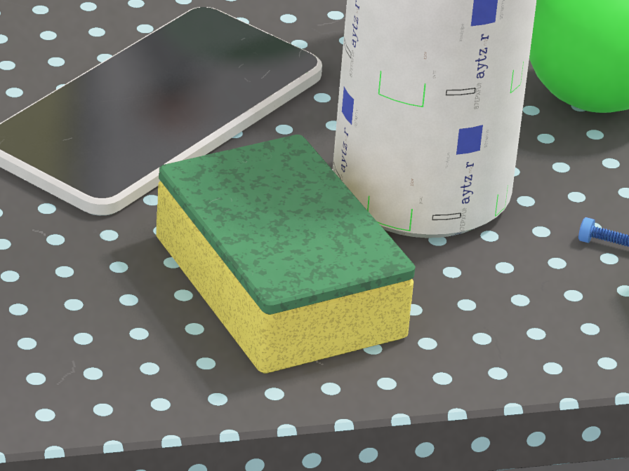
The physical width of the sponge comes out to 0.069 m.
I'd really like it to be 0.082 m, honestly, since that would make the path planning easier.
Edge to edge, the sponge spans 0.069 m.
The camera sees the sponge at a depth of 1.124 m.
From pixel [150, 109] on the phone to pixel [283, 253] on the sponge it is 0.144 m.
